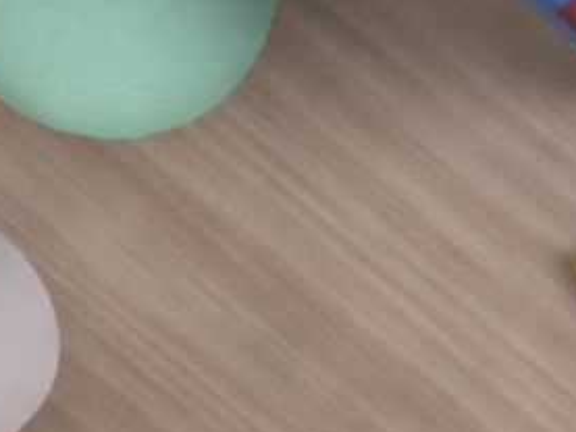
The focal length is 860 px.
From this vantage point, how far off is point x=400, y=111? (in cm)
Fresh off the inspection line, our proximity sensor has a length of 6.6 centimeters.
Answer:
17 centimeters
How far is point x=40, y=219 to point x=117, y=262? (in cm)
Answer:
2 centimeters
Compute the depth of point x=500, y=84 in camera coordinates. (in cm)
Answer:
16 centimeters
